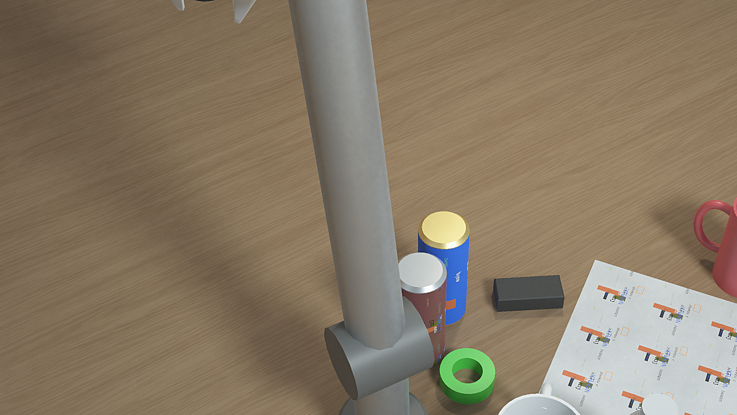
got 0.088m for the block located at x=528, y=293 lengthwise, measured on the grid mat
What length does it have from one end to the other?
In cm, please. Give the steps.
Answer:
Physical size = 8.8 cm, as given
There's nothing to calculate: the length is 8.8 cm.
